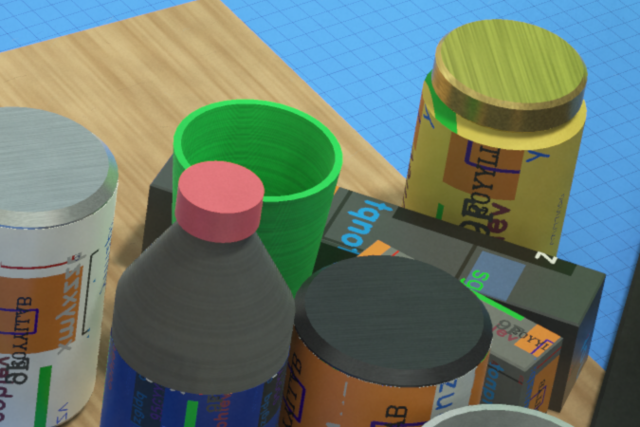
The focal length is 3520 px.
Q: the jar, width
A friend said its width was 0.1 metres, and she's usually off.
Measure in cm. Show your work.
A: Distance ≈ 143.8 cm
Edge pixels: (418, 113), (579, 148)
Apparent span = √((579 - 418)² + (148 - 113)²) = 165 px
Real span = distance × apparent span / focal length = 143.8 × 165 / 3520 = 6.7 cm
